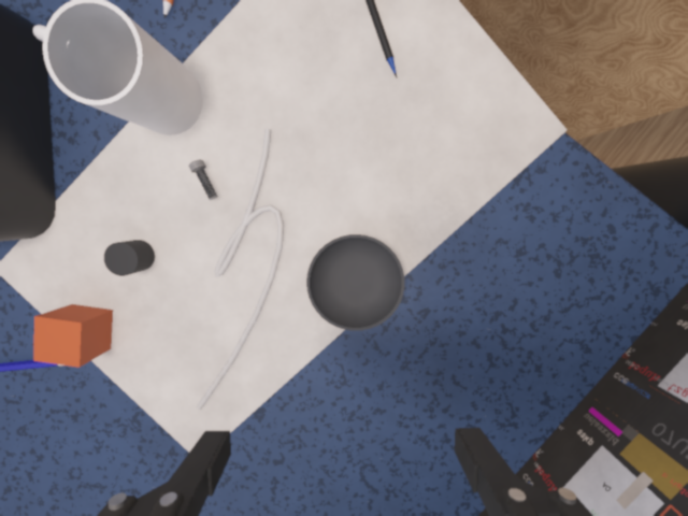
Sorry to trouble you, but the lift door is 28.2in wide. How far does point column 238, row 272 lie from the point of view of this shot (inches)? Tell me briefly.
14.4in from the camera.
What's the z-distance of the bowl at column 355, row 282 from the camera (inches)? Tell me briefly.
Roughly 14.1in from the viewpoint.
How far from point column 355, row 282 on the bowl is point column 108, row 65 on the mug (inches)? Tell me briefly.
Close to 11.5in.
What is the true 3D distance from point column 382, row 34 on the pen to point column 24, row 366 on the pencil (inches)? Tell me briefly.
About 19.8in.
